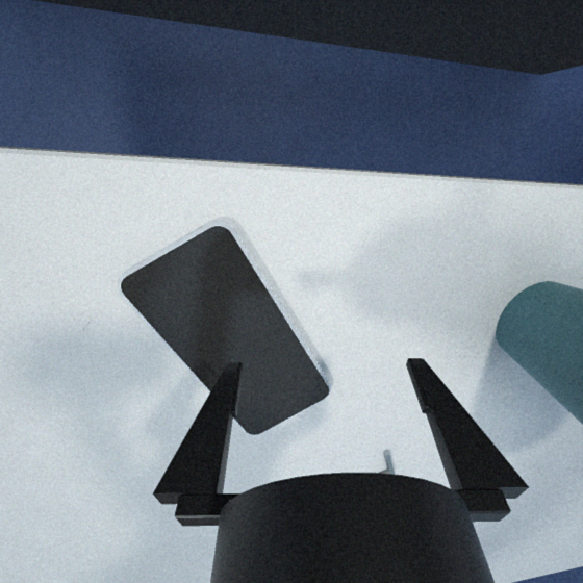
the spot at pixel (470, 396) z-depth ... 270 mm
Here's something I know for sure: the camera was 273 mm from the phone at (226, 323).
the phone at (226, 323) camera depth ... 273 mm
